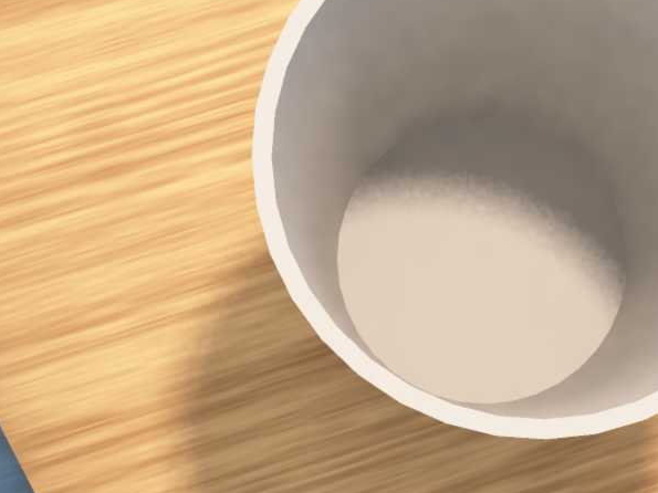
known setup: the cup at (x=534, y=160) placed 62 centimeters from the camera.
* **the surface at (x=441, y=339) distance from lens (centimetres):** 61
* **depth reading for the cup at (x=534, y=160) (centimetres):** 62
